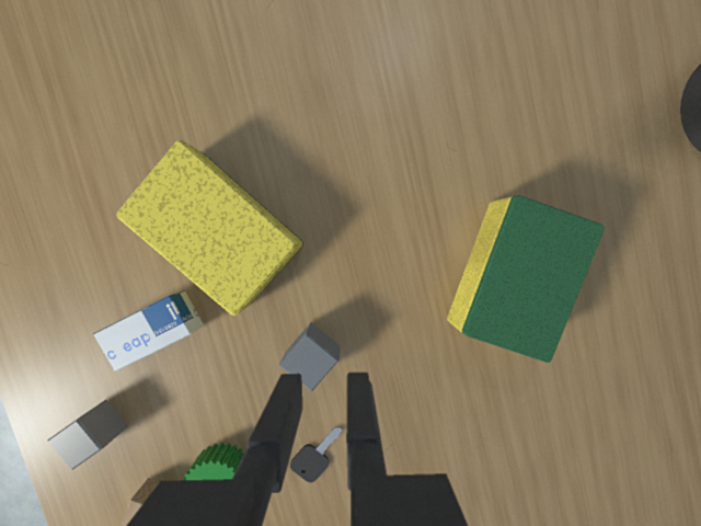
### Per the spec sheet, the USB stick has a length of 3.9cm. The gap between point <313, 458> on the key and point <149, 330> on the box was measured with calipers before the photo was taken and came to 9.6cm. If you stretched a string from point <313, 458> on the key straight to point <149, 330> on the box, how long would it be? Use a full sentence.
The segment joining point <313, 458> on the key and point <149, 330> on the box has a length of 9.6cm.

